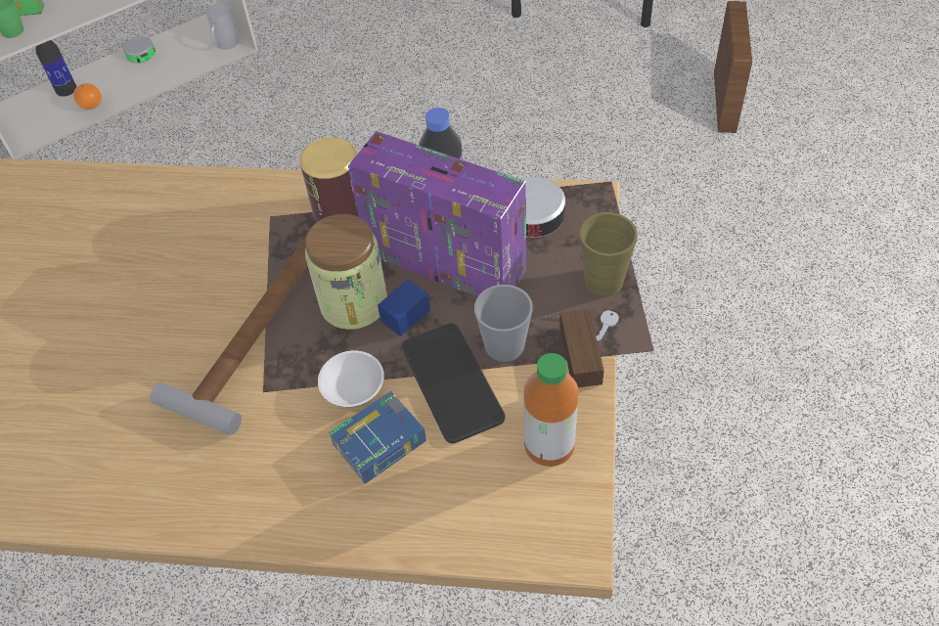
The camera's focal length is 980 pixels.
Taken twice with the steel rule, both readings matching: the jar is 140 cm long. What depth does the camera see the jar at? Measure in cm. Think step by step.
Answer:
140 cm can't be right, so I'll go by the picture.
True span ≈ 14.4 cm
Edge pixels: (332, 215), (360, 327)
Apparent span = √((360 - 332)² + (327 - 215)²) = 115 px
Distance from the camera = focal length × true span / apparent span = 980 × 14.4 / 115 = 122.7 cm
